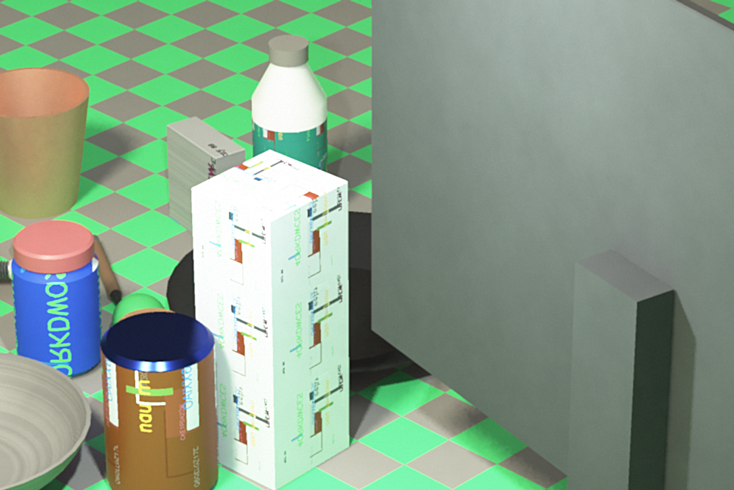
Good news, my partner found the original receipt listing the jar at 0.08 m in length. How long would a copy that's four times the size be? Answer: 0.32 m
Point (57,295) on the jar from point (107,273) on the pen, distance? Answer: 0.12 m
